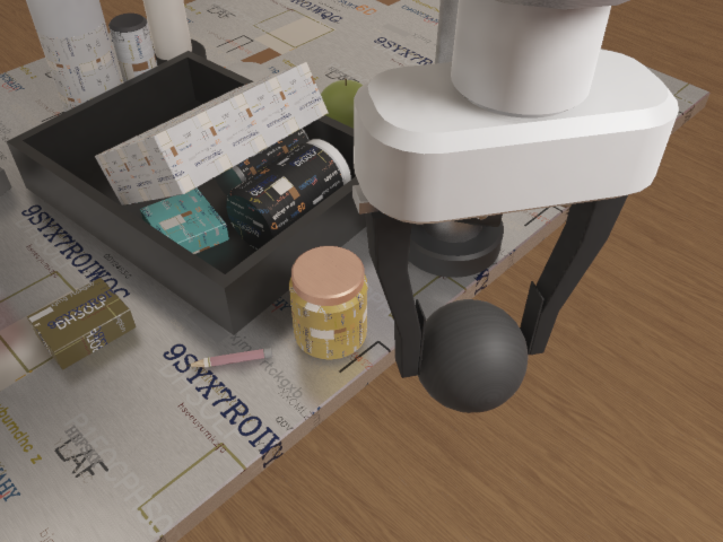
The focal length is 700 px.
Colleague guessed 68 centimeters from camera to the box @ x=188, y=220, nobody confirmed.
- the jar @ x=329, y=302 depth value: 68 centimeters
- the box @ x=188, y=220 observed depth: 85 centimeters
